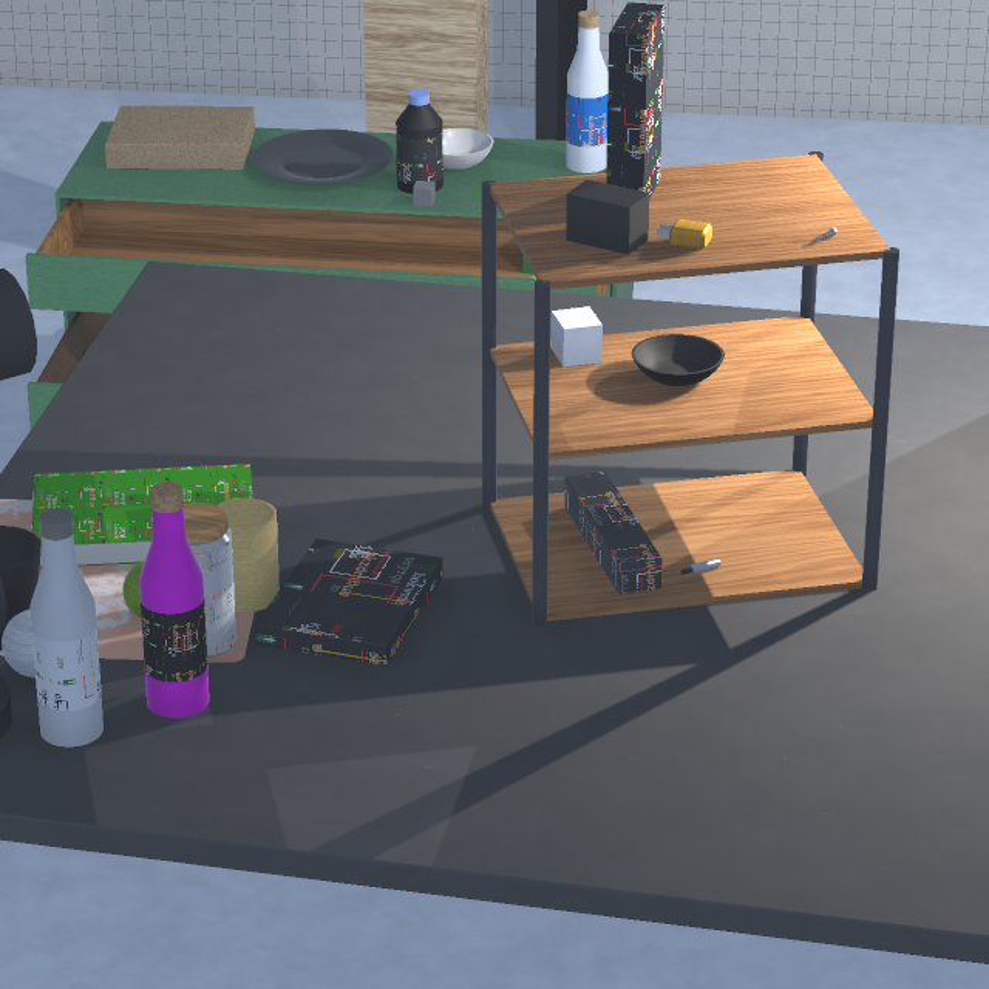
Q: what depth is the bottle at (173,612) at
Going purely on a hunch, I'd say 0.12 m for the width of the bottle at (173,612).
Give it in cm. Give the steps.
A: True size ≈ 5.8 cm
Opposite edges: (142, 601), (203, 598)
Size in pixels = √((203 - 142)² + (601 - 598)²) = 61 px
Focal length ≈ 3190 px
Depth = focal length · true size / size in pixels = 3190 · 5.8 / 61 = 303.3 cm
